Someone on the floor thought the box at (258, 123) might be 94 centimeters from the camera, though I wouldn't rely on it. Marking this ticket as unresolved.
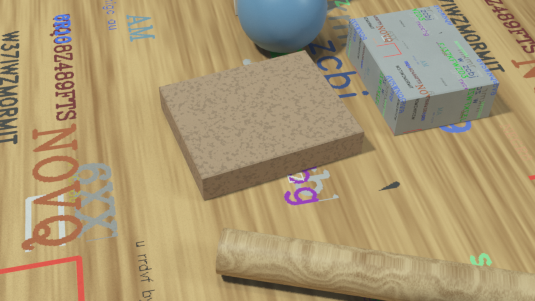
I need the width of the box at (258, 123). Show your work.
Distance from the camera ≈ 43.9 cm
Opposite edges: (178, 144), (338, 96)
Apparent size = √((338 − 178)² + (144 − 96)²) = 167 px
Focal length ≈ 700 px
Actual size = distance from the camera × apparent size ÷ focal length = 43.9 × 167 ÷ 700 = 10.5 cm
